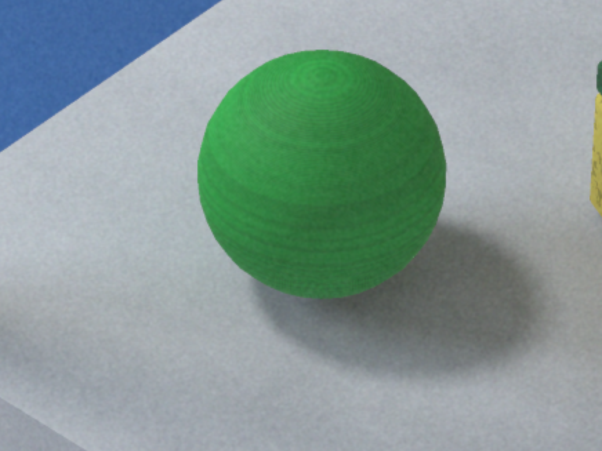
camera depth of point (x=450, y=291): 696mm
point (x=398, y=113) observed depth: 673mm
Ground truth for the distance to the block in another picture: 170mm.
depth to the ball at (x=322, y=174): 666mm
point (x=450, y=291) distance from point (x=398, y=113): 39mm
